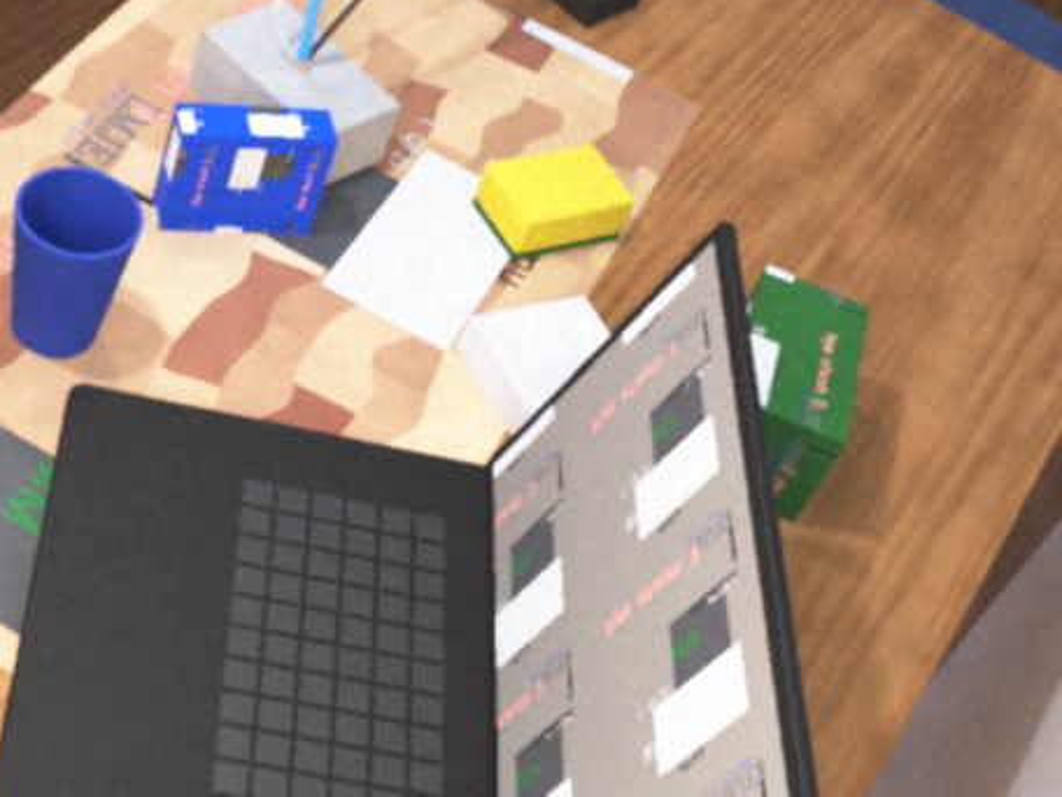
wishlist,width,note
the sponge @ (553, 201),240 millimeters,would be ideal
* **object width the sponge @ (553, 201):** 63 millimeters.
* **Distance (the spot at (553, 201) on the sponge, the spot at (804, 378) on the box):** 202 millimeters.
